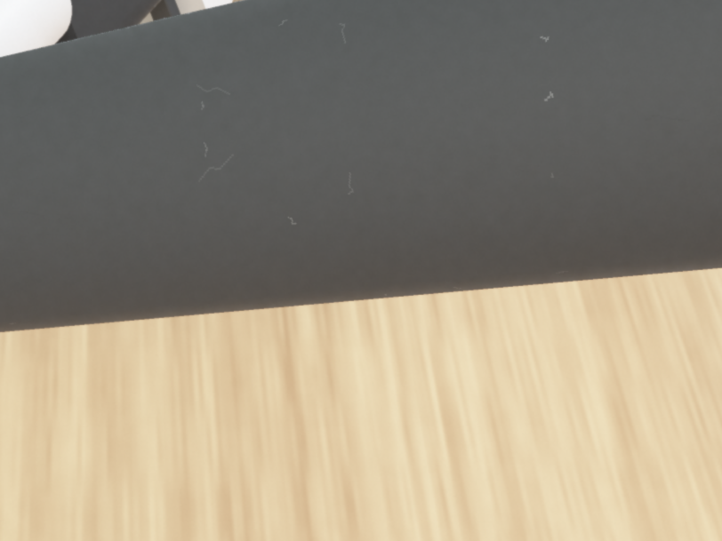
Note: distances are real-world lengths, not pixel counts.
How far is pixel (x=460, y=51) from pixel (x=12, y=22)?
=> roughly 24.6 cm
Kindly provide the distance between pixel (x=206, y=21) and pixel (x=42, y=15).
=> roughly 19.3 cm
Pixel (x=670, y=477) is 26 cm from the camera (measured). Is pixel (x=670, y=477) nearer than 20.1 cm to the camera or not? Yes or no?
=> no
